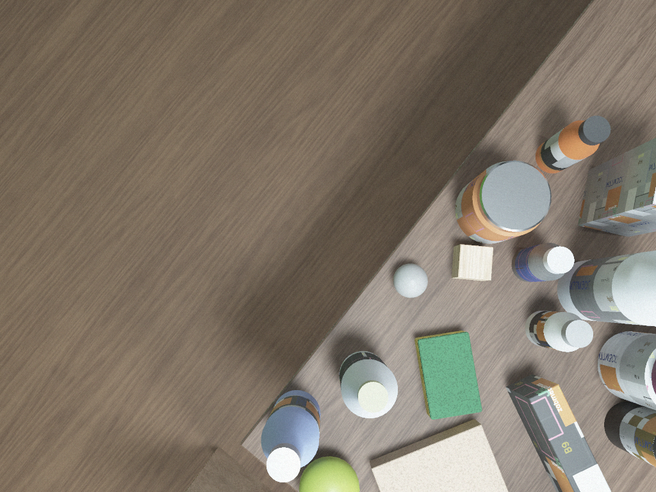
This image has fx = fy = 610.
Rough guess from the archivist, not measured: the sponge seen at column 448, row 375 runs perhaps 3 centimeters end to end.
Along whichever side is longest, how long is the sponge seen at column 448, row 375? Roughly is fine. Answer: ~10 centimeters.
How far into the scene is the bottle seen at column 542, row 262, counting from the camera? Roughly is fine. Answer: ~69 centimeters.
